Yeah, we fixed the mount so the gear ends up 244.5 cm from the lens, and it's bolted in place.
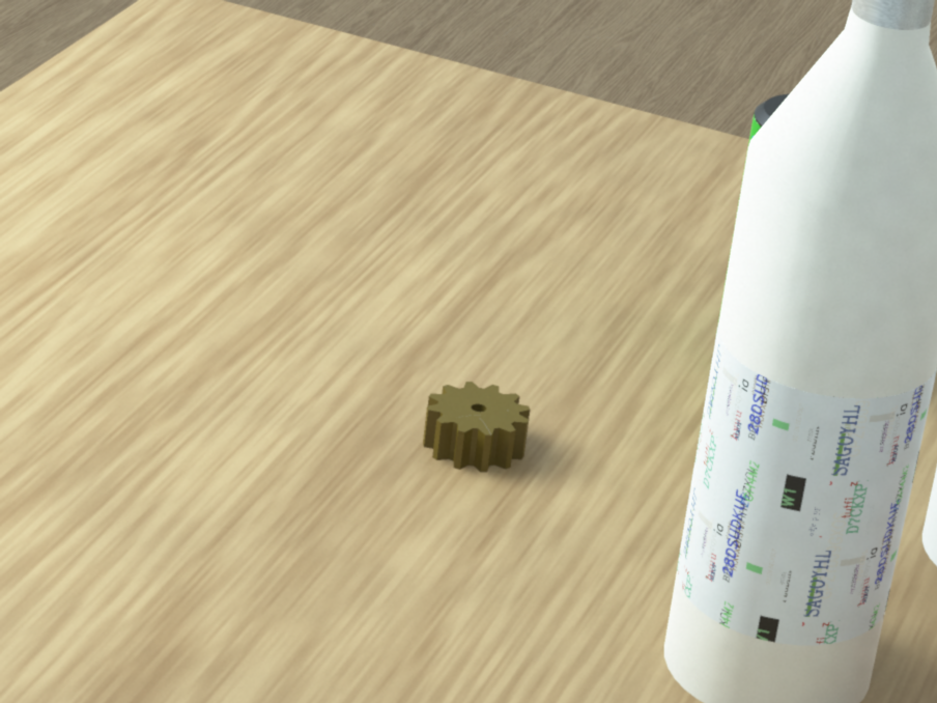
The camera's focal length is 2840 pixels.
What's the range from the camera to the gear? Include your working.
Depth: about 244.5 cm (your figure)
There's nothing to calculate: the depth is 244.5 cm.
